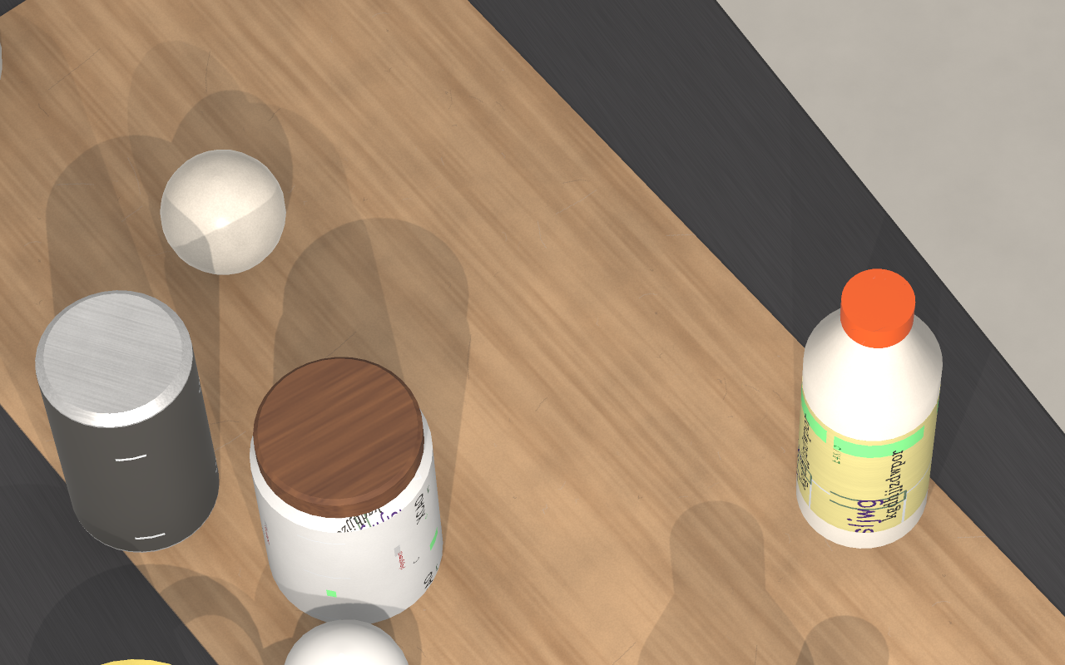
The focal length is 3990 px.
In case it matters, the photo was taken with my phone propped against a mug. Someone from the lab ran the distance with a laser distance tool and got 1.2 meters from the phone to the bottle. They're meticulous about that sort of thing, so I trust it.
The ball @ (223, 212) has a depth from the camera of 1.3 meters.
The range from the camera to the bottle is 1.2 meters.
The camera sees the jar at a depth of 1.2 meters.
